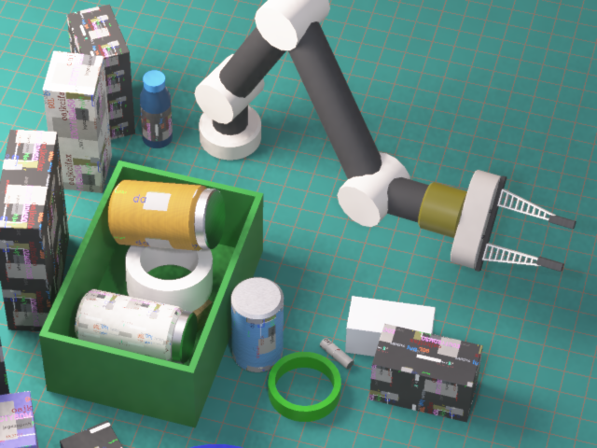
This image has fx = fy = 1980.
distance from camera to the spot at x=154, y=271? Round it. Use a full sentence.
Relative to the camera, the spot at x=154, y=271 sits at a depth of 2.7 metres.
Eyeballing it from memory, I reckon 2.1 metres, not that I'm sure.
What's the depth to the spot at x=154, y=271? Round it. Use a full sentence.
The spot at x=154, y=271 sits 2.7 metres from the camera.
